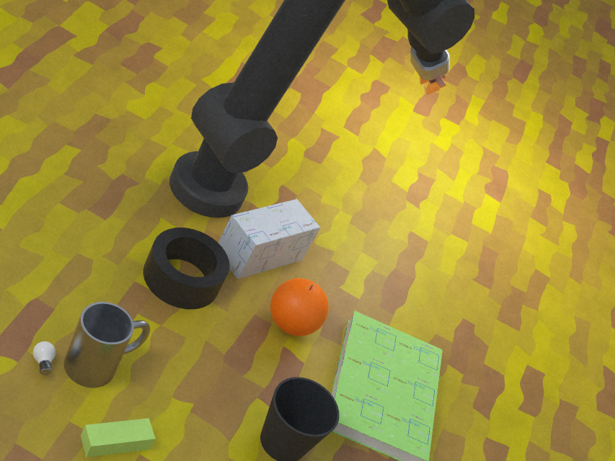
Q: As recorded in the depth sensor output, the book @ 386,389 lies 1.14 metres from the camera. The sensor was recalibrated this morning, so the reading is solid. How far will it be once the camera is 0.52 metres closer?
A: 0.62 metres
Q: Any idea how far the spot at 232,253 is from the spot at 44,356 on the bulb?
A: 0.28 metres
